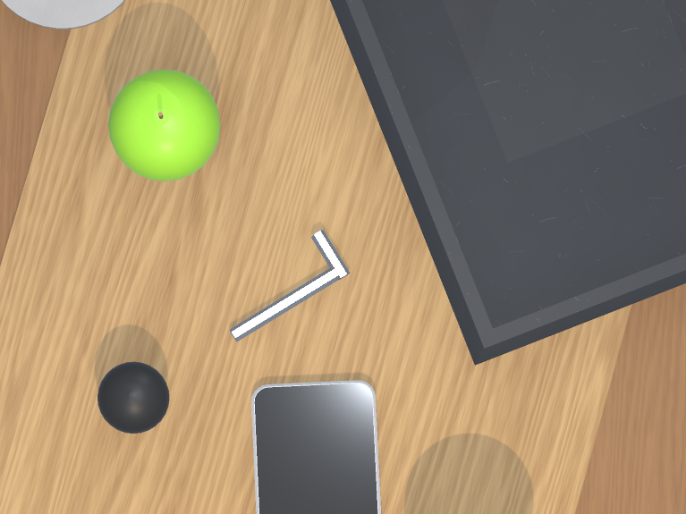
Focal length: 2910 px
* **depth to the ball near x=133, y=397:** 1.71 meters
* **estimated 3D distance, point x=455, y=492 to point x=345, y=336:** 0.11 meters
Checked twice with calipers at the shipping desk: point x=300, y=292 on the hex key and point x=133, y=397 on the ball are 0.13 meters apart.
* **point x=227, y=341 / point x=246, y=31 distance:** 0.2 meters
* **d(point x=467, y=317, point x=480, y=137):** 0.15 meters
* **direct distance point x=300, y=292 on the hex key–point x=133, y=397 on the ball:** 0.13 meters
